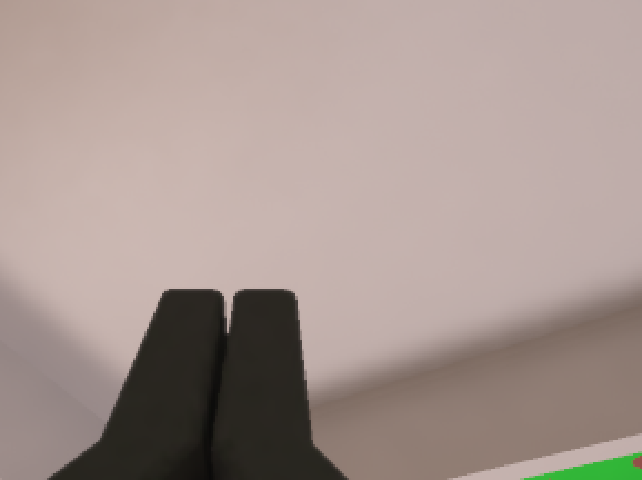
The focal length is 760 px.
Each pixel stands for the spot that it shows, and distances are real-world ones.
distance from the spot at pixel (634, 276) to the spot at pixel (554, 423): 42 millimeters
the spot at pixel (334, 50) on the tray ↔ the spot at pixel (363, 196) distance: 40 millimeters
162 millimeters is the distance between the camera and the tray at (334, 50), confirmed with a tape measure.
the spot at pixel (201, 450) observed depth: 72 millimeters
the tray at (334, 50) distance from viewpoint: 162 millimeters
